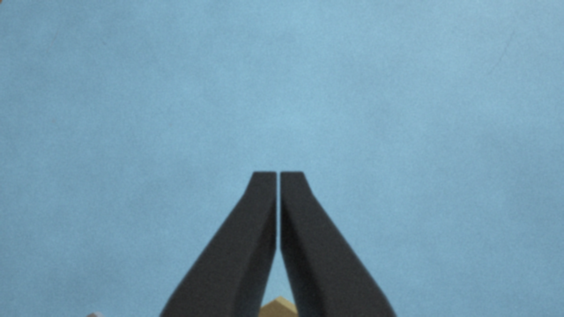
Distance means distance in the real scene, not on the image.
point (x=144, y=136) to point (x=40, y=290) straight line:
0.1 meters
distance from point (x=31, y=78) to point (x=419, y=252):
0.24 meters
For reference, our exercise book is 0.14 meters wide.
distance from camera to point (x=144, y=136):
0.21 meters
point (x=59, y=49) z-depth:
0.23 meters
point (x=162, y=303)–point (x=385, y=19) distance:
0.19 meters
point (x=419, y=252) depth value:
0.18 meters
